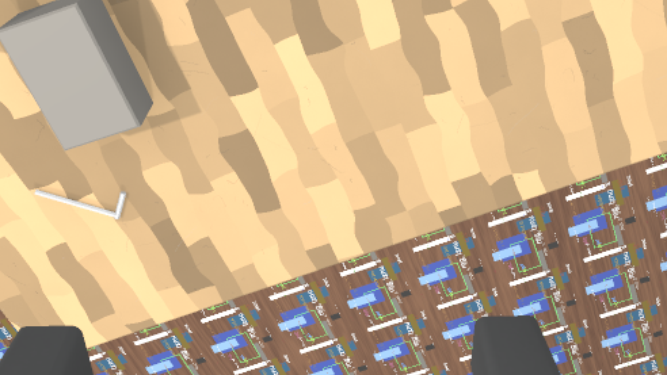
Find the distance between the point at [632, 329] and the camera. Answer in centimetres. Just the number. 168.4
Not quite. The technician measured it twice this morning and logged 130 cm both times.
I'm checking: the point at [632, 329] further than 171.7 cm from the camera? nope
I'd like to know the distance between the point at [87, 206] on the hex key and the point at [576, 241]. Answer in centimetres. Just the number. 100.8
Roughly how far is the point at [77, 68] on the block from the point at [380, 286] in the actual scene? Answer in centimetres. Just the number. 100.3
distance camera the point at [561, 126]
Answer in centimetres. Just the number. 32.8
